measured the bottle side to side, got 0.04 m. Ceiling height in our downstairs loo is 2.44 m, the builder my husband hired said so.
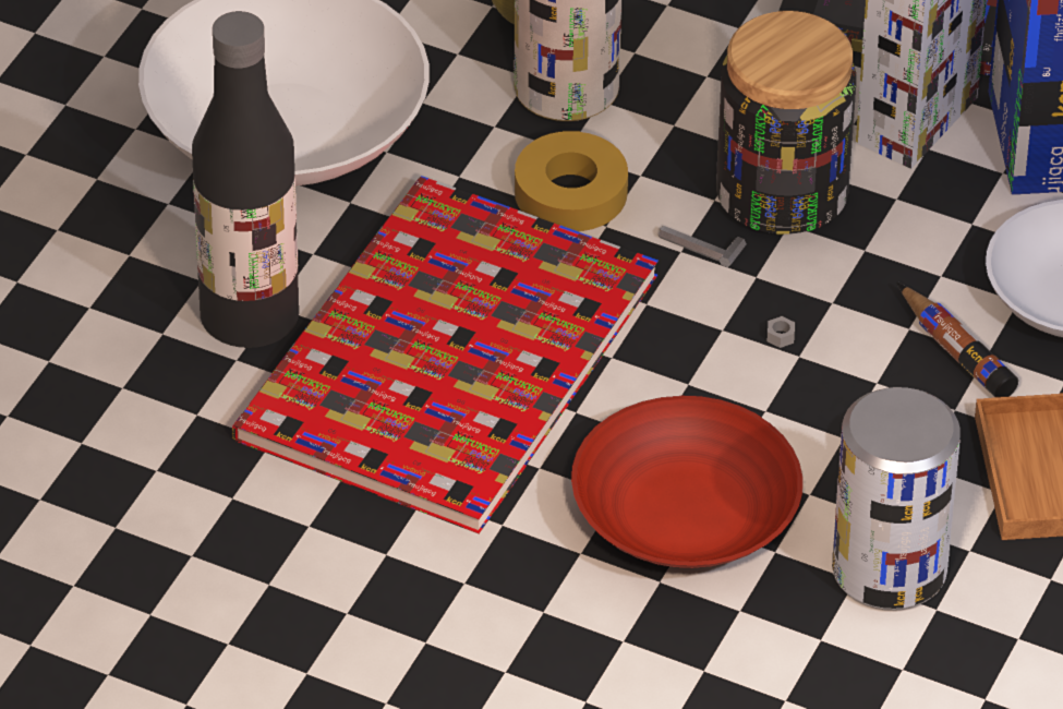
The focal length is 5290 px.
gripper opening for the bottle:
0.04 m
